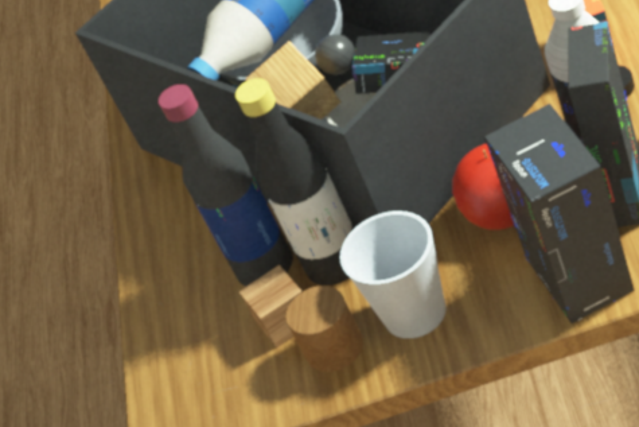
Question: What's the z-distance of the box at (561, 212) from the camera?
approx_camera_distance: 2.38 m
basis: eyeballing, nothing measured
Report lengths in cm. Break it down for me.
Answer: Actual span: about 18.8 cm
Endpoints: (528, 113), (596, 309)
Span in pixels = sqrt((596 - 528)^2 + (309 - 113)^2) = 207 px
Focal length: about 1570 px
Depth = focal length * actual span / span in pixels = 1570 * 18.8 / 207 = 142.6 cm
